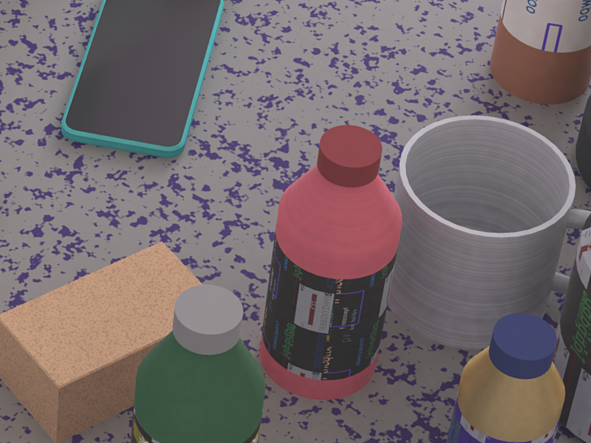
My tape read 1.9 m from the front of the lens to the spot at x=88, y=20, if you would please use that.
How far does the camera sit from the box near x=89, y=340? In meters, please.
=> 1.58
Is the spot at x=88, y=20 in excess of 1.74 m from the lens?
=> Yes
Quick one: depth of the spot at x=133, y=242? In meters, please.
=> 1.73
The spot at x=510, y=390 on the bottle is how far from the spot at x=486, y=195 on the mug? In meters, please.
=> 0.28
